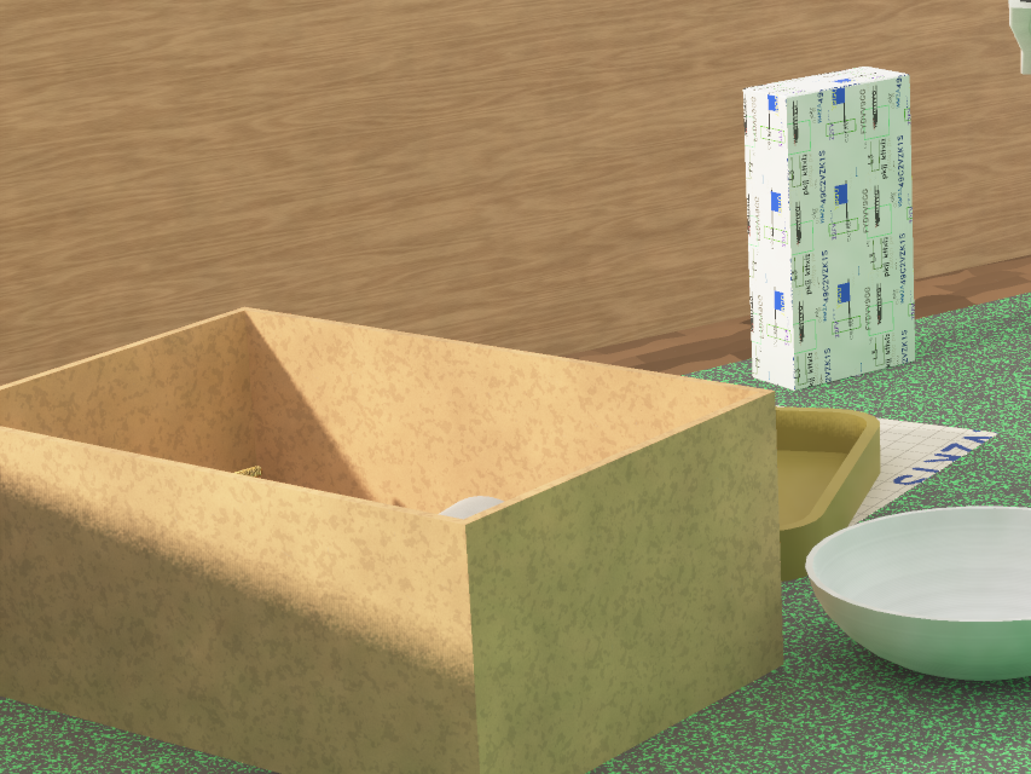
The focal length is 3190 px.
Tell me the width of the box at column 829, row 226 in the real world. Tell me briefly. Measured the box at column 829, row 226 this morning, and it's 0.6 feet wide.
0.6 feet
